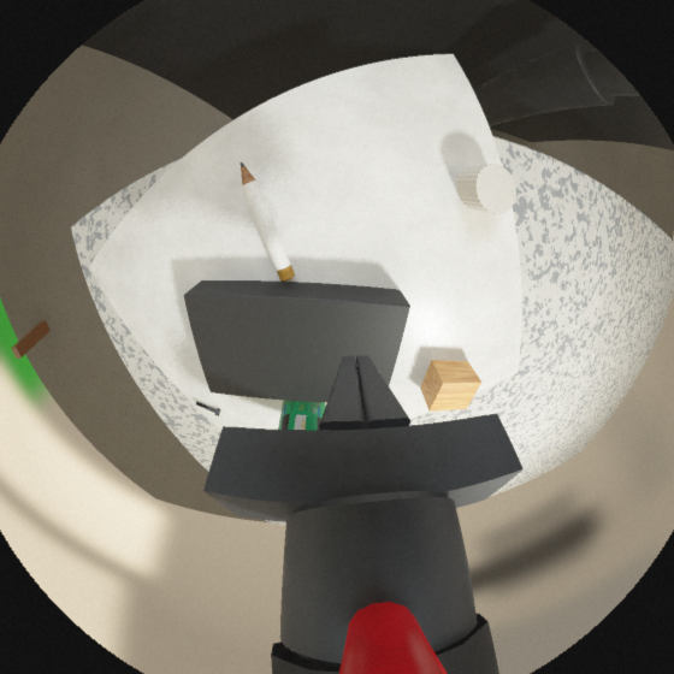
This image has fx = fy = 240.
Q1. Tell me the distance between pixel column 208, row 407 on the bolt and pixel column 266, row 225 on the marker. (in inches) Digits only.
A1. 9.6

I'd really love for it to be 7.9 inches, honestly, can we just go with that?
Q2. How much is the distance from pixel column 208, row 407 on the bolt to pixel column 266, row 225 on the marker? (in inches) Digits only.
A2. 9.6

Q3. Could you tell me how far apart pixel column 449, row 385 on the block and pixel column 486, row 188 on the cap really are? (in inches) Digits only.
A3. 7.2

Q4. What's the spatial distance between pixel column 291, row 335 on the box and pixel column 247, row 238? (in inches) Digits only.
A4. 3.5

